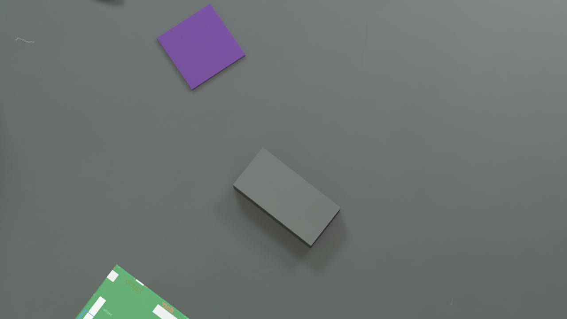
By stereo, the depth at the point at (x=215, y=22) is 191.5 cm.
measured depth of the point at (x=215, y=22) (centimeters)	191.5
